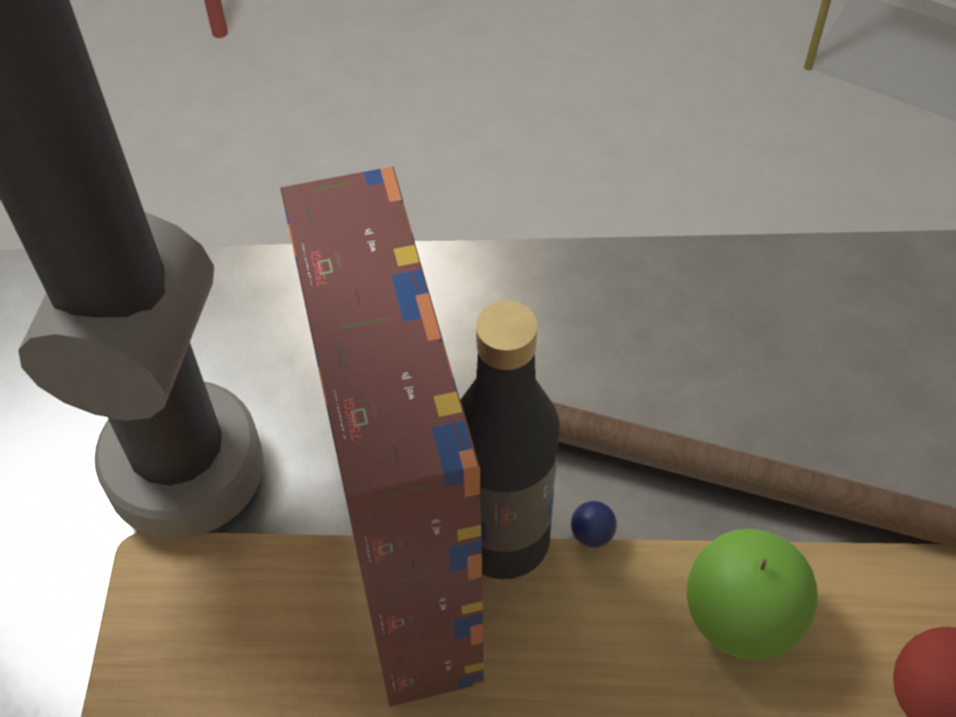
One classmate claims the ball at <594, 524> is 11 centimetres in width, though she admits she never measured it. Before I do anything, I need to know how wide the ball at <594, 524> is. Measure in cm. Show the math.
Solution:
Depth ≈ 77.1 cm
Edges: (577, 540), (610, 507)
Apparent size = √((610 - 577)² + (540 - 507)²) = 47 px
Focal length ≈ 1230 px
Physical size = depth · apparent size / focal length = 77.1 · 47 / 1230 = 2.9 cm
